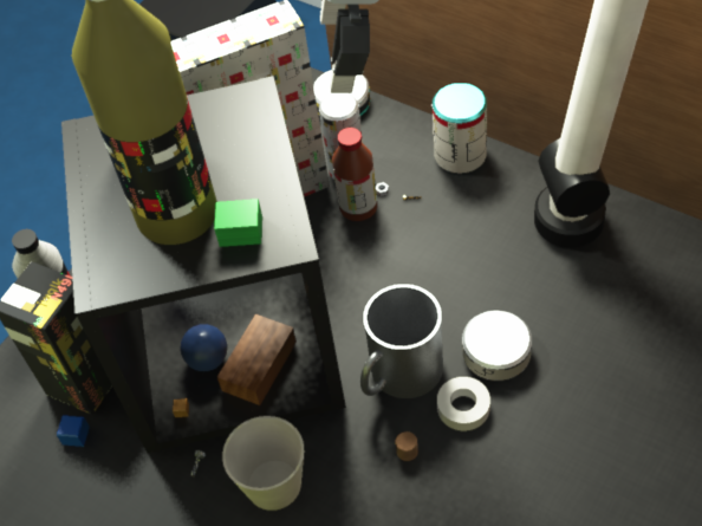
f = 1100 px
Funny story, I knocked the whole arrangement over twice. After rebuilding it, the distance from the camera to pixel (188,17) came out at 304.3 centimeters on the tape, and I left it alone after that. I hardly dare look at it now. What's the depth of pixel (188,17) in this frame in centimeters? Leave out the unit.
304.3

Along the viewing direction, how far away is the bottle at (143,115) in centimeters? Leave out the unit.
107.6

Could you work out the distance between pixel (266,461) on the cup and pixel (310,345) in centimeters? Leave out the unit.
17.5

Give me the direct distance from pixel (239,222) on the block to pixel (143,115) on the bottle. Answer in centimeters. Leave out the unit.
18.2

